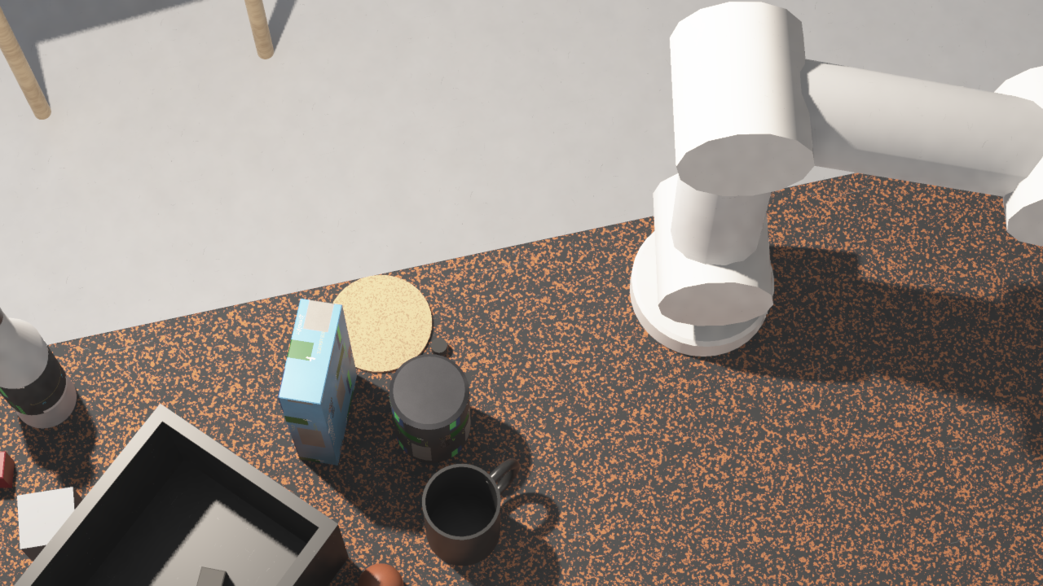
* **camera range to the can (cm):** 155
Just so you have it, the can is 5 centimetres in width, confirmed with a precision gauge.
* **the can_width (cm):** 5
